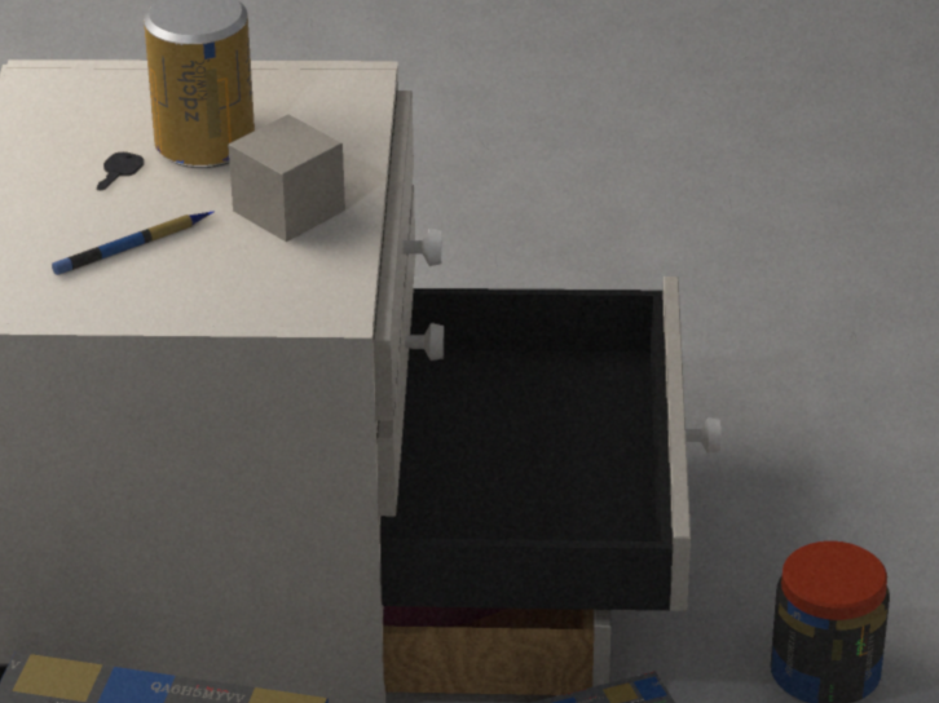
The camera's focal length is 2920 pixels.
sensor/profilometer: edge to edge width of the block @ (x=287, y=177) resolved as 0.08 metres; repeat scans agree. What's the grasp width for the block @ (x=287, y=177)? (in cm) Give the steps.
True span = 8.0 cm (from the question)
Answer: 8.0 cm
